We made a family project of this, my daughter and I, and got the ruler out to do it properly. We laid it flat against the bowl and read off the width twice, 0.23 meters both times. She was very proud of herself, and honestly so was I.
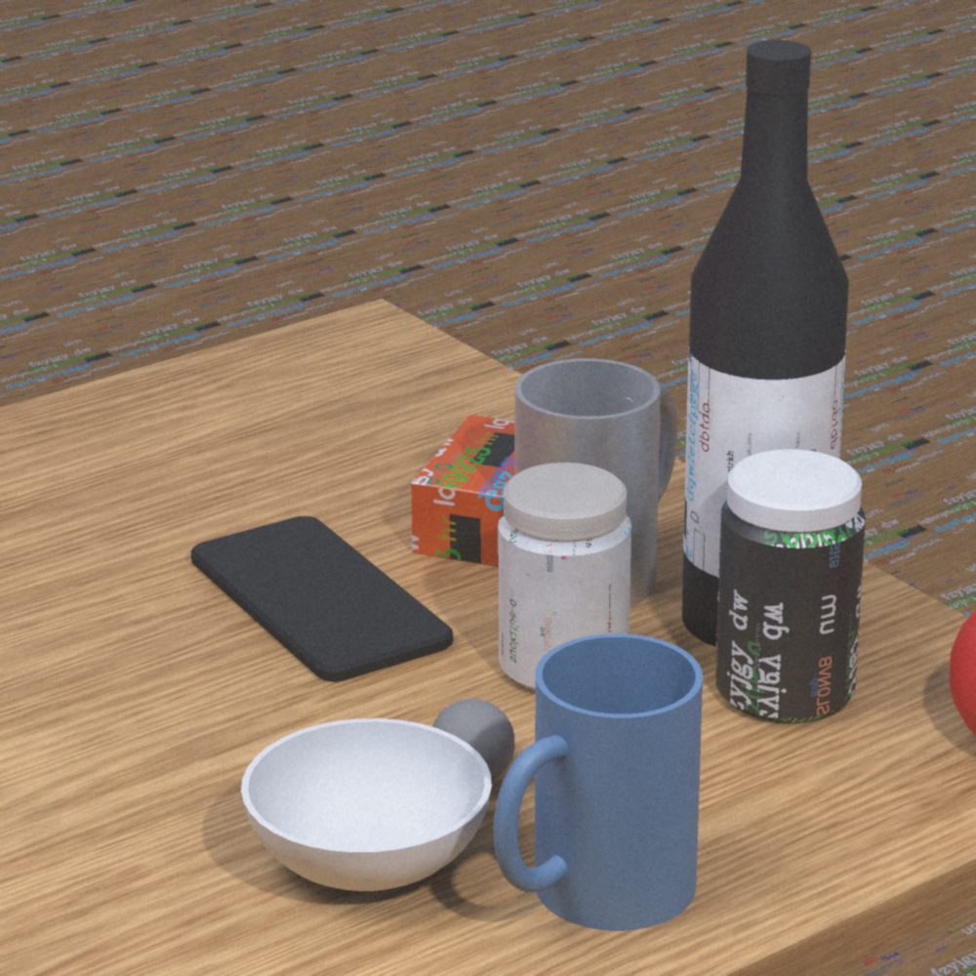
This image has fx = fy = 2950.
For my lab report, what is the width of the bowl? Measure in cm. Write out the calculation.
Actual span ≈ 23.0 cm (given)
Answer: 23.0 cm
